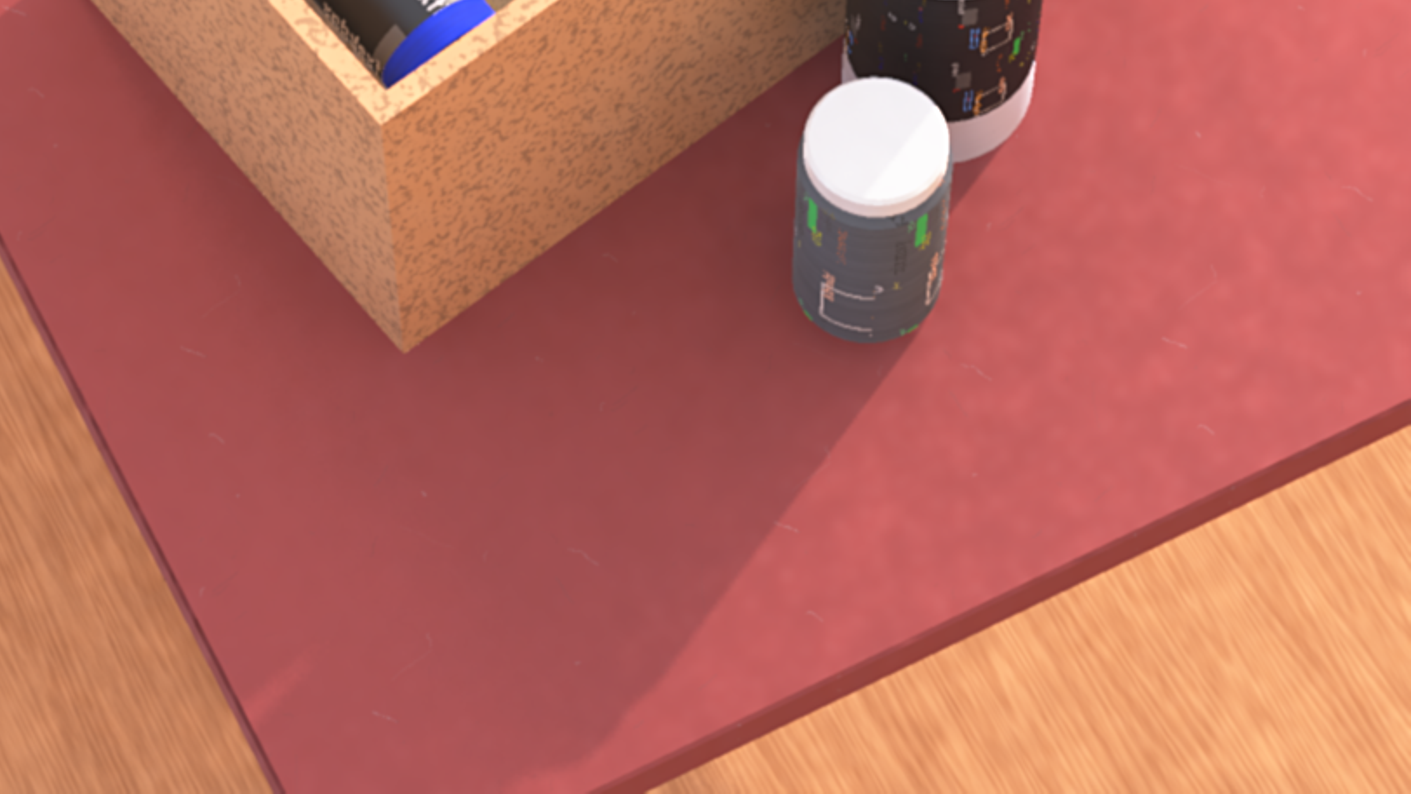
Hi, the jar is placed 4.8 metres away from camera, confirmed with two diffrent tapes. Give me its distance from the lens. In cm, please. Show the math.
Depth = 480.0 cm (given)
So the depth is 480.0 cm.
